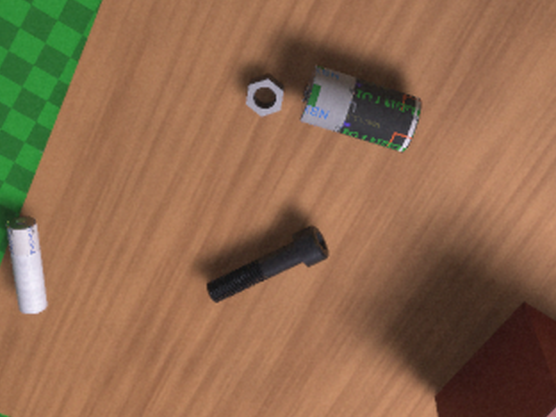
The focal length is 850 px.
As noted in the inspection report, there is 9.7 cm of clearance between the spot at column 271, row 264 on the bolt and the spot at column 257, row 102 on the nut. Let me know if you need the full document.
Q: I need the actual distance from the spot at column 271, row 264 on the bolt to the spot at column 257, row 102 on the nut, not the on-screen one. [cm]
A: 9.7 cm
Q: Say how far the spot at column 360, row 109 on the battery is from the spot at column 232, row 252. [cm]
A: 13 cm
